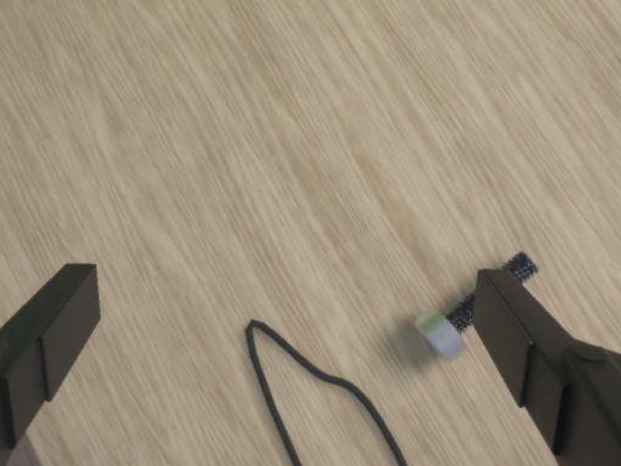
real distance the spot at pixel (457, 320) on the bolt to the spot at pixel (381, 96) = 14.1 cm.
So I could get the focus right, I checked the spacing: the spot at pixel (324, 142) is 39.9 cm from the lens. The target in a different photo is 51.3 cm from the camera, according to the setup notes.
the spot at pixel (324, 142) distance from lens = 39.9 cm.
